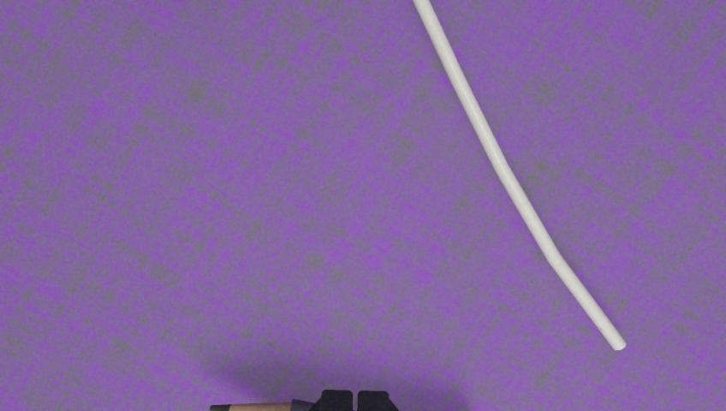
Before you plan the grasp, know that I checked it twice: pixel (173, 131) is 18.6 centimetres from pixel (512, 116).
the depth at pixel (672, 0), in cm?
26.9 centimetres
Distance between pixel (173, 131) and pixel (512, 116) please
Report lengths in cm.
18.6 centimetres
